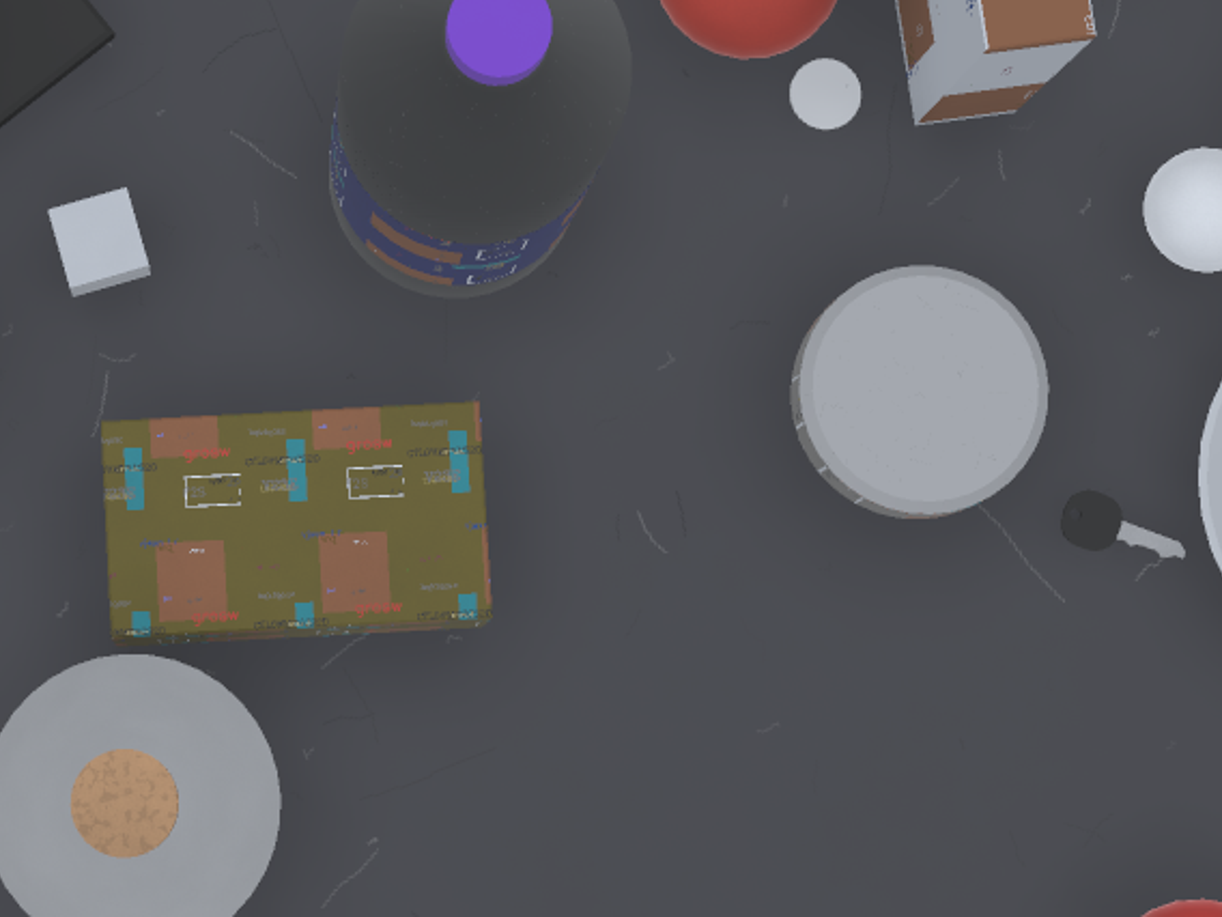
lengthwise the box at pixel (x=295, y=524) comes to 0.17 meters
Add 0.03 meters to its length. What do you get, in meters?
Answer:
0.2 meters
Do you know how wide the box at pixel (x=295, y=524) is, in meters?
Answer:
0.1 meters
